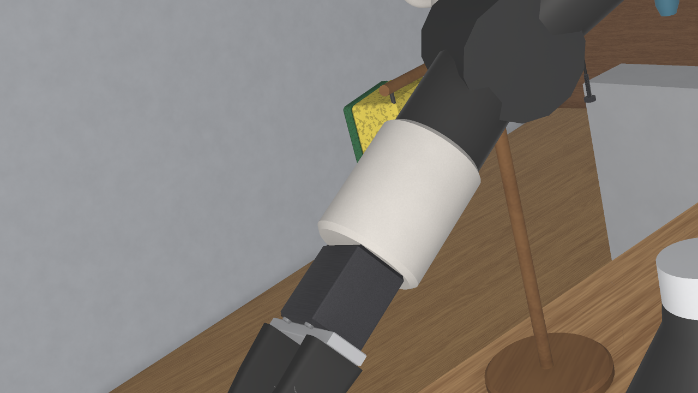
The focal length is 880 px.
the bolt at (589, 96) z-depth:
73.4 cm.
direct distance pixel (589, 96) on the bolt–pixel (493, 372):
25.9 cm.
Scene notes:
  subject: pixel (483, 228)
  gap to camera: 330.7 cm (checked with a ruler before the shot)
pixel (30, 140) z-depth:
262.3 cm.
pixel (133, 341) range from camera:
292.2 cm.
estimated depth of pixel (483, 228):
330.7 cm.
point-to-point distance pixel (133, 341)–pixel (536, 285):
237.1 cm.
